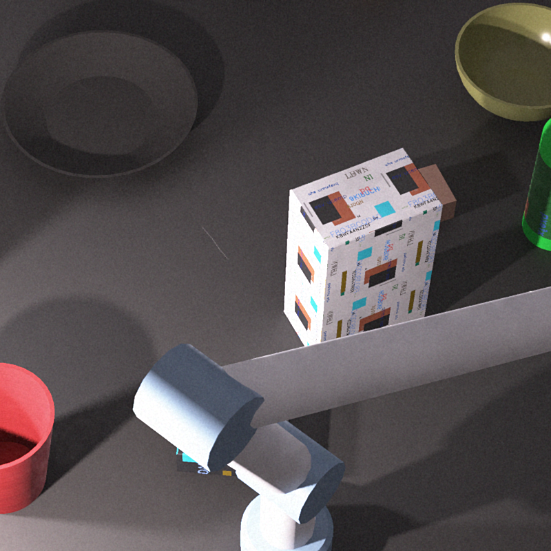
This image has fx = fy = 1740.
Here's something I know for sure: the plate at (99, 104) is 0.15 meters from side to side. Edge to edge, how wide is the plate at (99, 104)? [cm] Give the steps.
Actual span = 15.0 cm (as stated)
There's nothing to calculate: the width is 15.0 cm.
